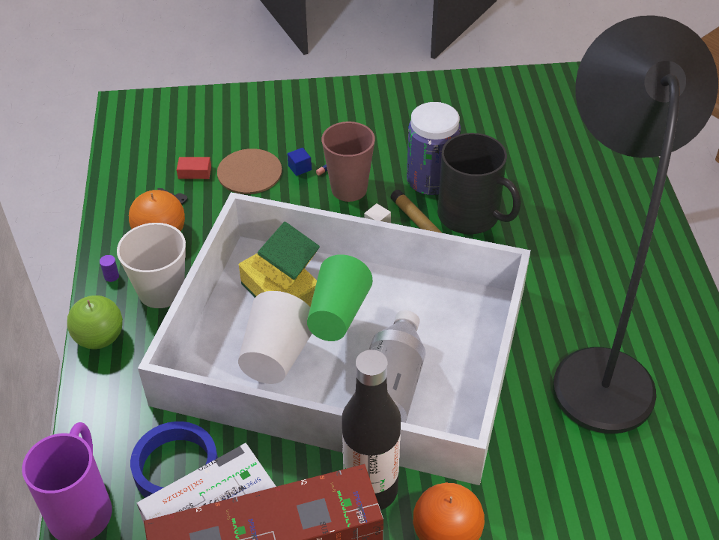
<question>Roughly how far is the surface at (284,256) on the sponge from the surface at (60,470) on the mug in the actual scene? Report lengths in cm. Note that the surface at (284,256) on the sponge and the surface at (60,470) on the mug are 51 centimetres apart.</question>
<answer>51</answer>
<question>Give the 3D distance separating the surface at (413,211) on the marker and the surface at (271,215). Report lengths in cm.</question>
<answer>27.5</answer>
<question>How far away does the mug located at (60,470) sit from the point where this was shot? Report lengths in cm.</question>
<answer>148.9</answer>
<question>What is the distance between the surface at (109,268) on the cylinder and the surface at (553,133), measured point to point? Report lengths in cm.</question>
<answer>94.7</answer>
